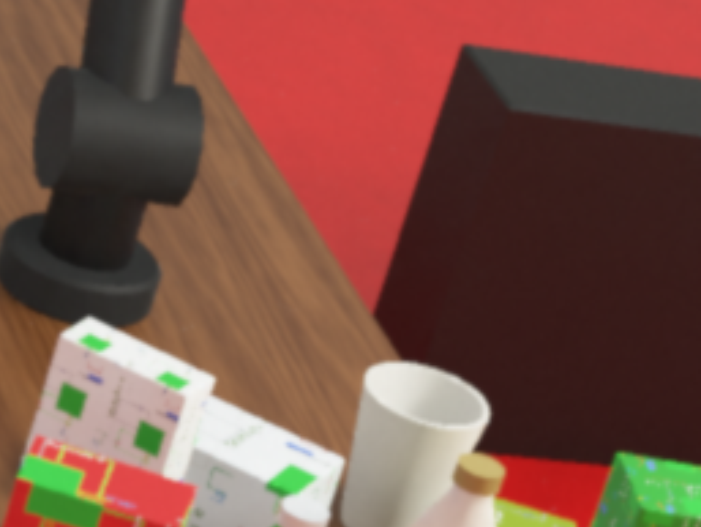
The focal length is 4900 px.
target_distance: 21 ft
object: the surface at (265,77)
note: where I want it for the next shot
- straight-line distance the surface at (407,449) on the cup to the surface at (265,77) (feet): 8
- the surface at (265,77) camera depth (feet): 19
